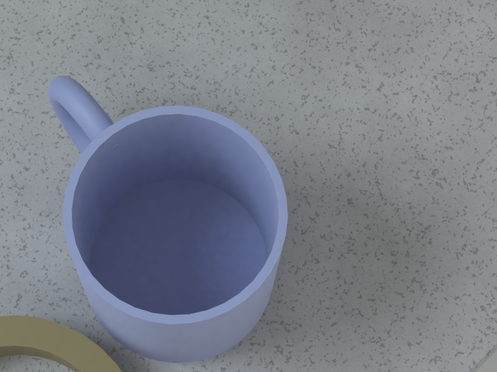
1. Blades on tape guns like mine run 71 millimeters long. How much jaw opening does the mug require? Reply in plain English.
75 millimeters or so.
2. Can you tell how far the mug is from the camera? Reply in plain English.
Somewhere near 604 millimeters.
